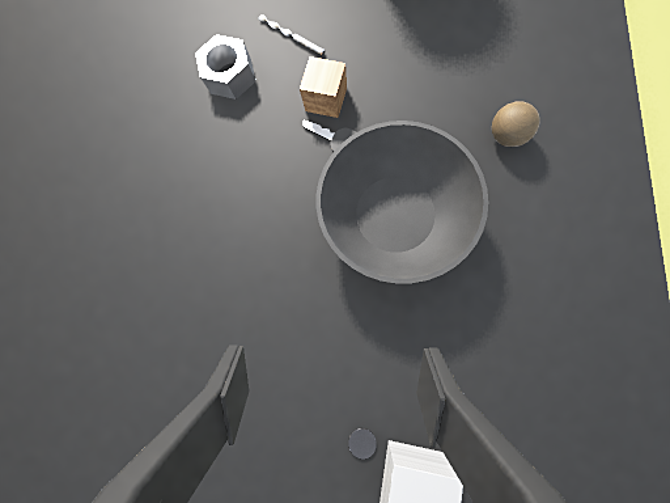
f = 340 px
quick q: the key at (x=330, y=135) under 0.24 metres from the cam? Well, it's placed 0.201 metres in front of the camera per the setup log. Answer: Yes.
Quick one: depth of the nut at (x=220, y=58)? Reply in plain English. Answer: Relative to the camera, the nut at (x=220, y=58) sits at a depth of 0.211 metres.
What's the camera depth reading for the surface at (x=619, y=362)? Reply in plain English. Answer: Measured from the camera, the surface at (x=619, y=362) is 0.169 metres away.
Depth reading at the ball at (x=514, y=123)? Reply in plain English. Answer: The z-distance from the camera to the ball at (x=514, y=123) is 0.174 metres.
